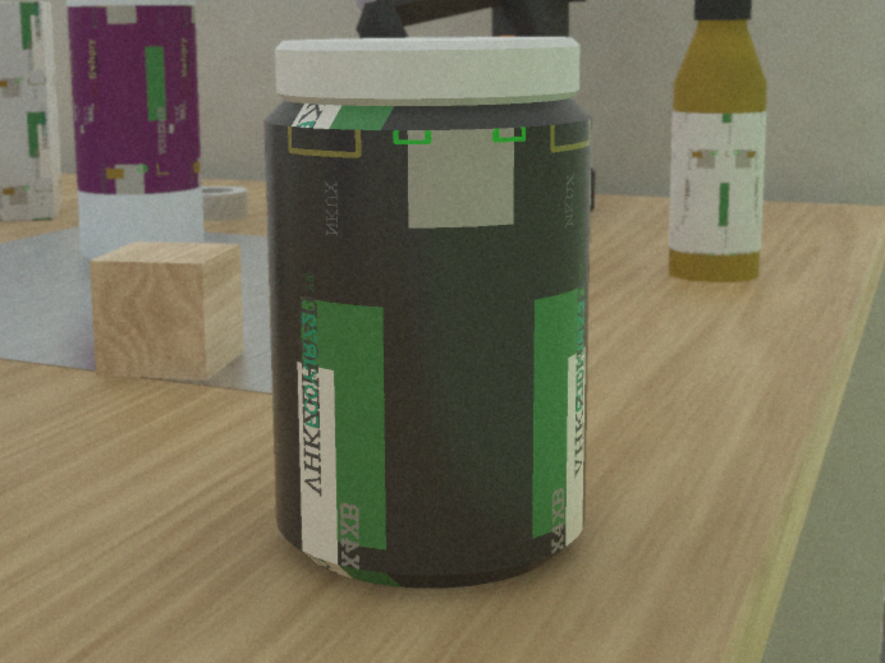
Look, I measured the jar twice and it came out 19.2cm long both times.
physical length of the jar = 19.2cm
